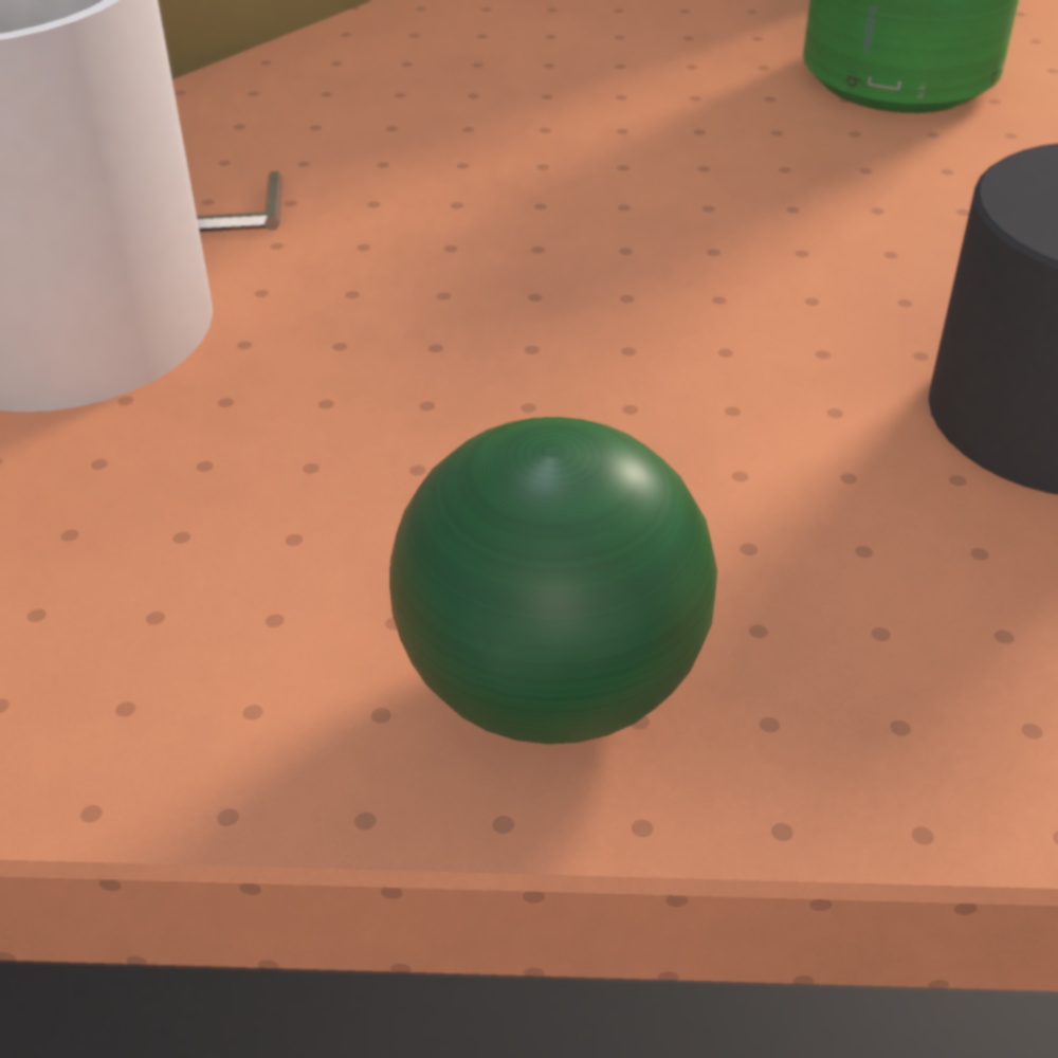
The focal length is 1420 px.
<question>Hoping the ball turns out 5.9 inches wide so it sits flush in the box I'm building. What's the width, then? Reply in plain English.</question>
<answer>I'd estimate 2.1 inches.</answer>
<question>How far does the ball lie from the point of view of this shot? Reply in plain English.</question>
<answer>8.6 inches.</answer>
